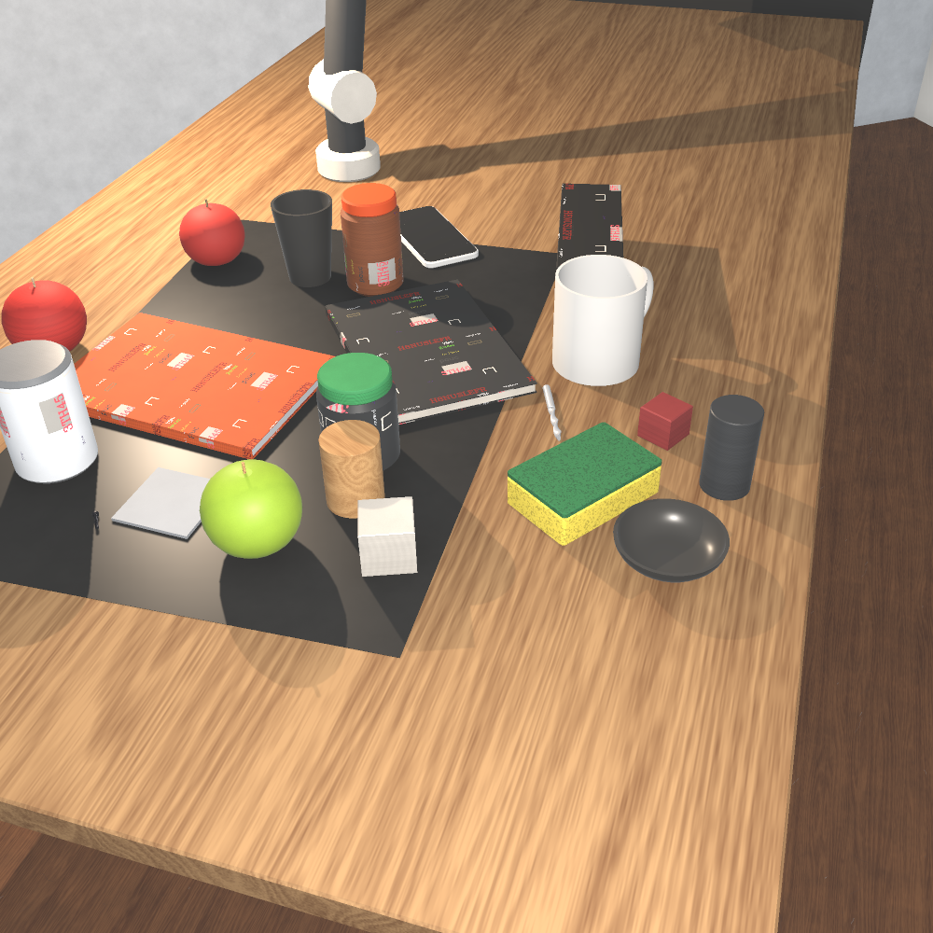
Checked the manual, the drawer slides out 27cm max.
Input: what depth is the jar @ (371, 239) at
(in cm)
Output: 117.1 centimeters
